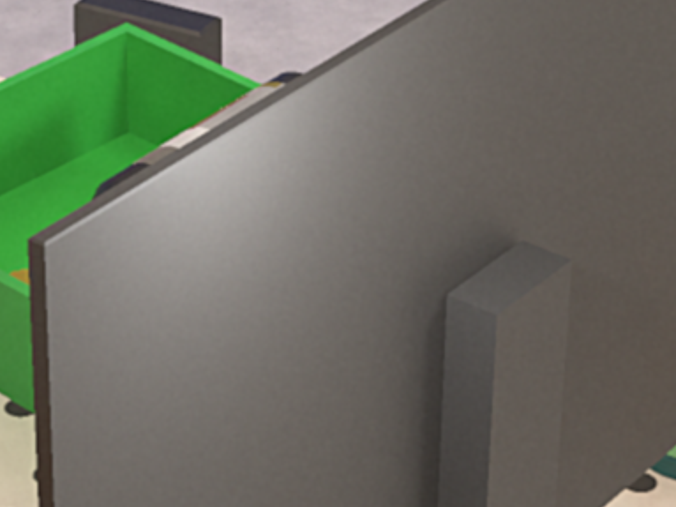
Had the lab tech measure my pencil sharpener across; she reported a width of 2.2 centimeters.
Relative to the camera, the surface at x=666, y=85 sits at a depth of 133.9 centimeters.
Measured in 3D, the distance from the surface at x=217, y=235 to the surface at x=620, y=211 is 30.8 centimeters.
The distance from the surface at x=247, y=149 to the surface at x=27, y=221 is 74.8 centimeters.
